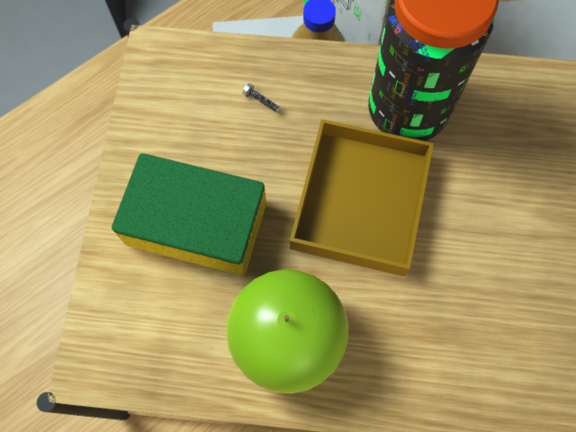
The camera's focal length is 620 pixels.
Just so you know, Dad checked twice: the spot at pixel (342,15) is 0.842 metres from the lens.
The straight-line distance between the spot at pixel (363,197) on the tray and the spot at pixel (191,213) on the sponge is 0.16 metres.
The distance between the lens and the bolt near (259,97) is 0.604 metres.
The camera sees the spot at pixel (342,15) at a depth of 0.842 metres.
